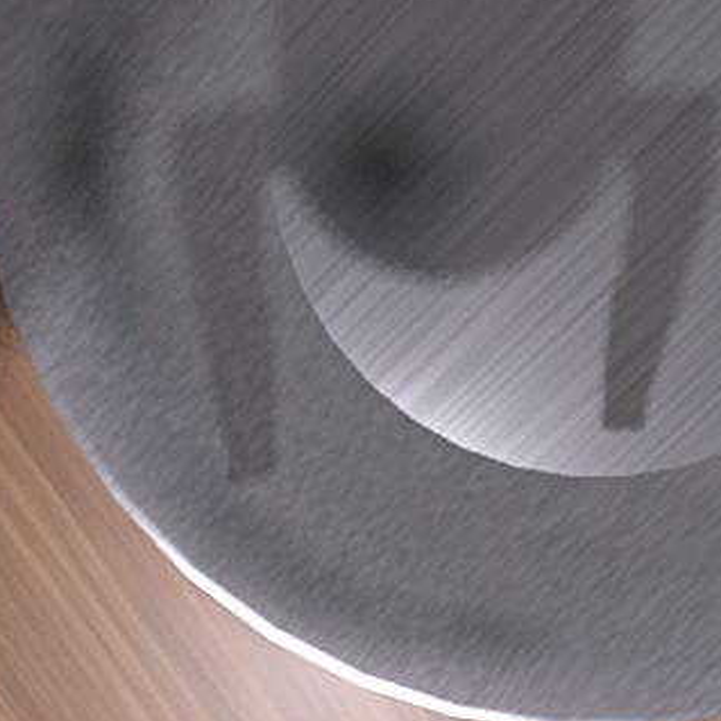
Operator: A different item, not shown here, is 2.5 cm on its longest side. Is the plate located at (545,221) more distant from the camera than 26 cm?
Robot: no
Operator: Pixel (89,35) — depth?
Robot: That's 20.4 cm.
